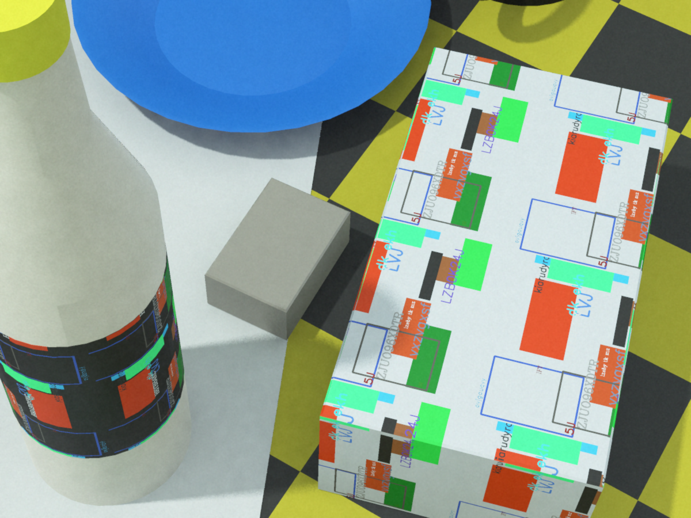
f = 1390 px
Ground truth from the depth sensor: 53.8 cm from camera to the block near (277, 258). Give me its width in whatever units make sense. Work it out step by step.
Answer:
Depth = 53.8 cm, as given
Edge pixels: (235, 230), (321, 284)
Size in pixels = sqrt((321 - 235)^2 + (284 - 230)^2) = 102 px
True size = depth * size in pixels / focal length = 53.8 * 102 / 1390 = 3.9 cm
